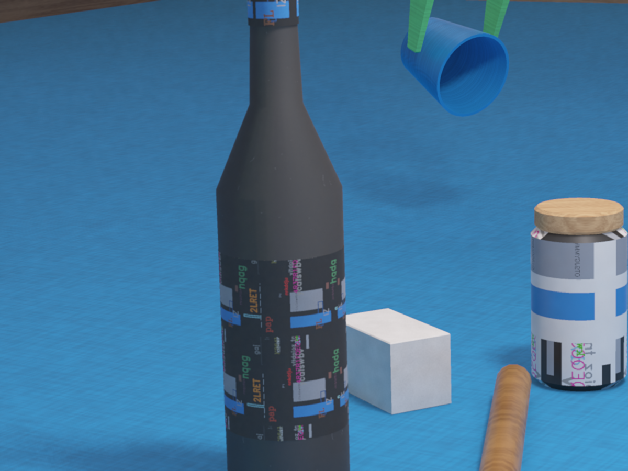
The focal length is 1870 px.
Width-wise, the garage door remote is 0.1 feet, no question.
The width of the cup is 0.3 feet.
